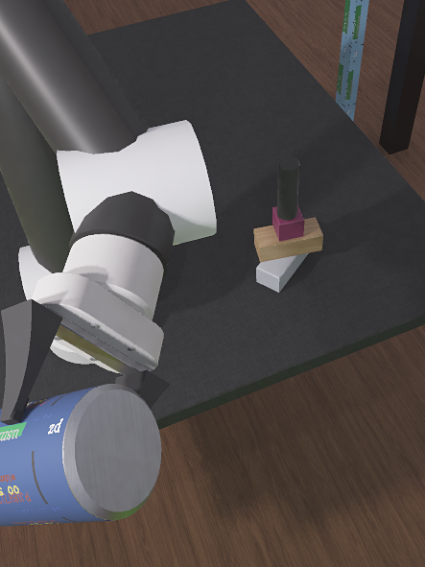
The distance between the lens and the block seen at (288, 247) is 77.2cm.
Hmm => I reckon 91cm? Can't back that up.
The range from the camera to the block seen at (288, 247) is 77.2cm.
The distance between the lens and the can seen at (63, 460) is 32.3cm.
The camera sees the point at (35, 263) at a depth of 66.9cm.
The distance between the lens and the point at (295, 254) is 78.8cm.
